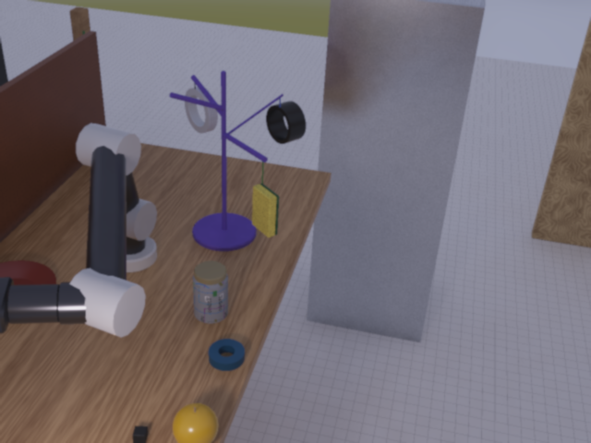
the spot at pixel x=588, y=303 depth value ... 2.88 metres.
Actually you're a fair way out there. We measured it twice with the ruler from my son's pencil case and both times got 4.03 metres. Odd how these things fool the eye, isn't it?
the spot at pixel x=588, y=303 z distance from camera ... 4.03 metres.
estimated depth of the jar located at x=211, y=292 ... 1.99 metres.
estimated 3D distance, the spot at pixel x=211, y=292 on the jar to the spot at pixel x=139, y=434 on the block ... 0.46 metres.
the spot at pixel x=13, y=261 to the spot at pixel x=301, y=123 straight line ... 1.02 metres.
